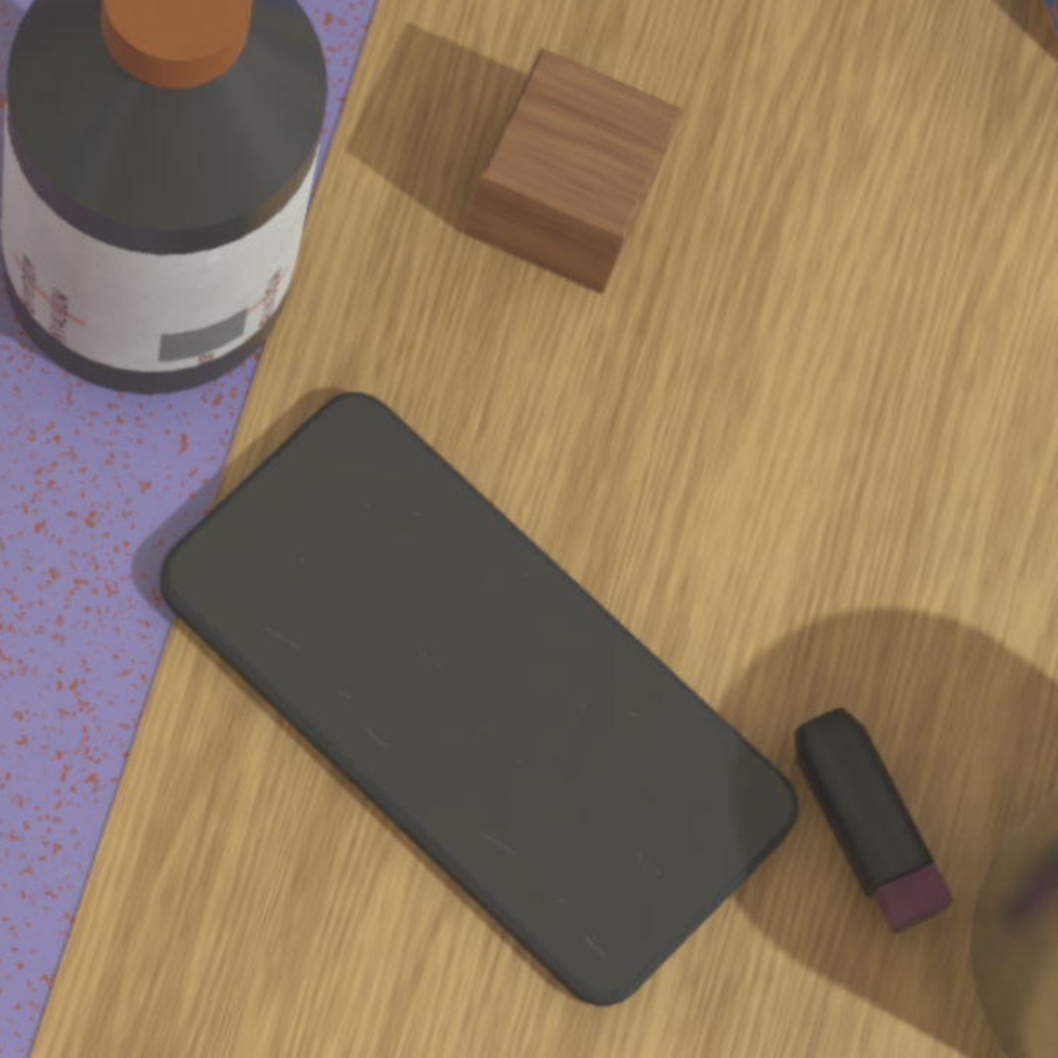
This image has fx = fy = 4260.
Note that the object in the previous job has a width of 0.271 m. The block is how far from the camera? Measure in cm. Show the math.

Real size ≈ 3.6 cm
Edges: (498, 138), (644, 202)
Apparent size = √((644 - 498)² + (202 - 138)²) = 159 px
Depth = focal length × real size / apparent size = 4260 × 3.6 / 159 = 96.5 cm
